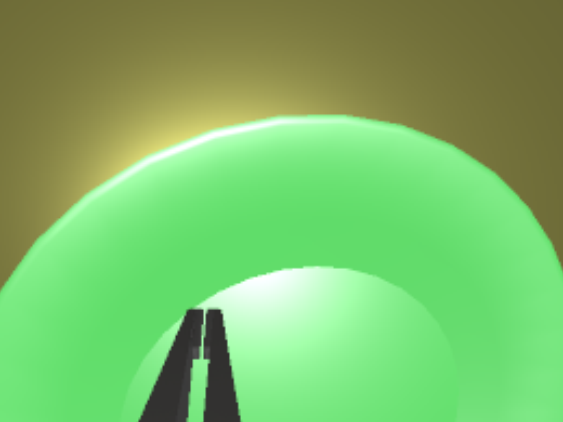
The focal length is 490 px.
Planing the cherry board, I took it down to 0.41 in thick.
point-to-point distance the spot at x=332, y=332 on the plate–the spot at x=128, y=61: 5 in
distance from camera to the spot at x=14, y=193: 6 in
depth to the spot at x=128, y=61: 6 in
